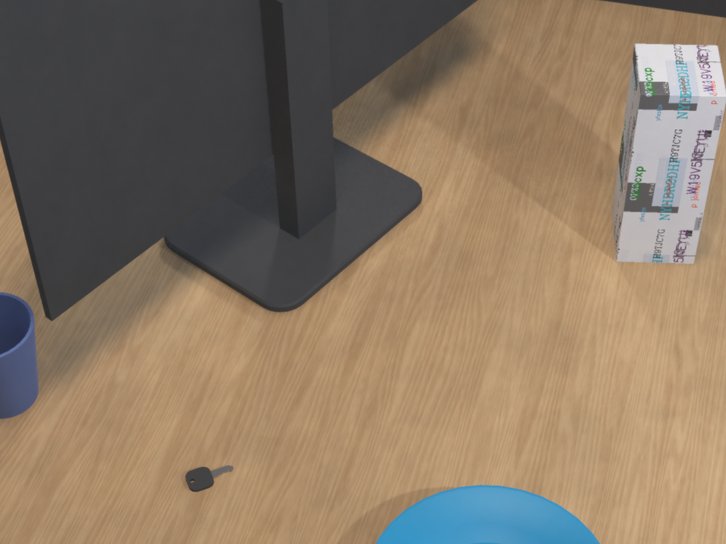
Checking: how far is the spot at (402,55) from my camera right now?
Somewhere near 143.3 centimetres.
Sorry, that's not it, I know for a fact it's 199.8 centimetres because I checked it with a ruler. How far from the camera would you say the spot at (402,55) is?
The depth is 199.8 centimetres.
